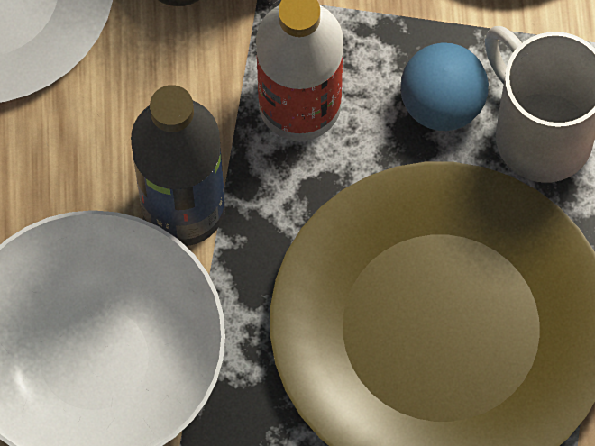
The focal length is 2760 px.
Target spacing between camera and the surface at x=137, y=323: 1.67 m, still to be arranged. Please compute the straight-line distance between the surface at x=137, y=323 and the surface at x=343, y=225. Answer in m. About 0.17 m.
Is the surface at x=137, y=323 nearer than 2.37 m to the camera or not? Yes.
